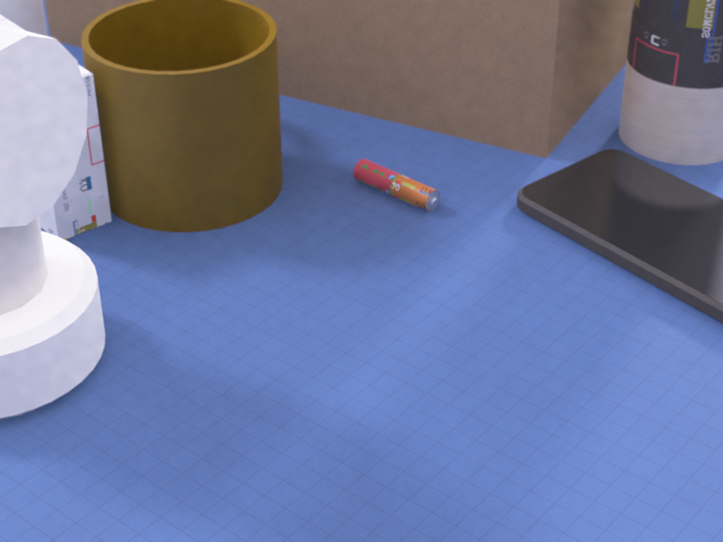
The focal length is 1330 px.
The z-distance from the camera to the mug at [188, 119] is 21.9 inches.
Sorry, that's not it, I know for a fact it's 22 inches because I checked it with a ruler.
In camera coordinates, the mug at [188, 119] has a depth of 22 inches.
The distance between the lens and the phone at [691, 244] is 22.2 inches.
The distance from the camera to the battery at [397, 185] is 23.9 inches.
